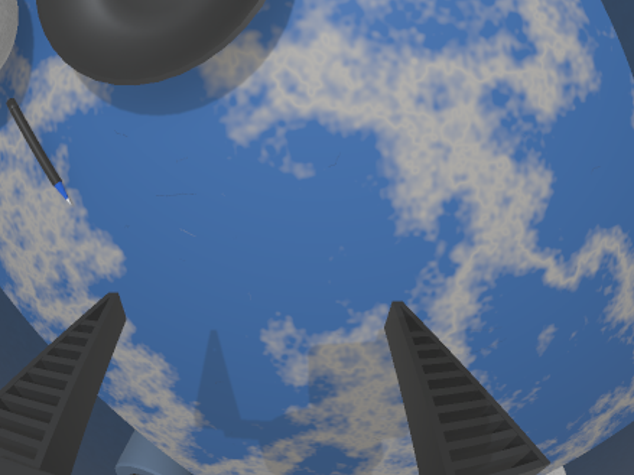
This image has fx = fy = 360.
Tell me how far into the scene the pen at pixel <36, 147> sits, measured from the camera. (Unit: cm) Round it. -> Approx. 19 centimeters.
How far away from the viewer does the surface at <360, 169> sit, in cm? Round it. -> Approx. 20 centimeters.
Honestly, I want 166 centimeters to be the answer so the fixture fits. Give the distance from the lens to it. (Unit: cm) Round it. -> Approx. 20 centimeters.
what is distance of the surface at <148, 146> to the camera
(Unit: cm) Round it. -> Approx. 20 centimeters.
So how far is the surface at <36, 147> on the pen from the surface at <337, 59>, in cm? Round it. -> Approx. 21 centimeters.
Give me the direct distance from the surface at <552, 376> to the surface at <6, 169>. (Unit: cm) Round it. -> Approx. 48 centimeters.
